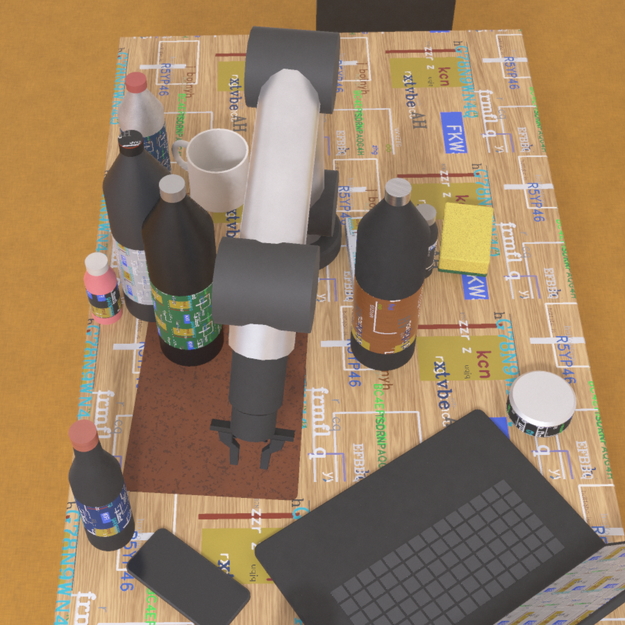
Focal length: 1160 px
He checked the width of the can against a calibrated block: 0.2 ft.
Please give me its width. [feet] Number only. 0.2
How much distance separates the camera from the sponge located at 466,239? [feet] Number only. 3.9
